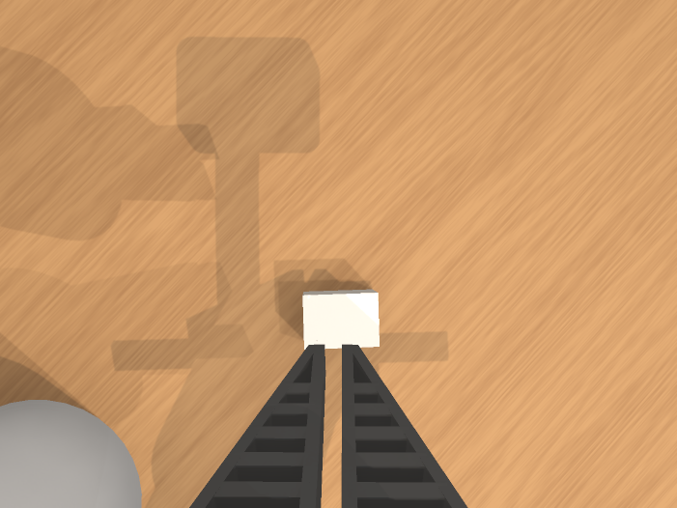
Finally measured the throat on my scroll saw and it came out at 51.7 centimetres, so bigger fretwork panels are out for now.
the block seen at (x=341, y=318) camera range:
18.2 centimetres
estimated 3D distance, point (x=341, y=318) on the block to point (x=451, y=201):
7.4 centimetres
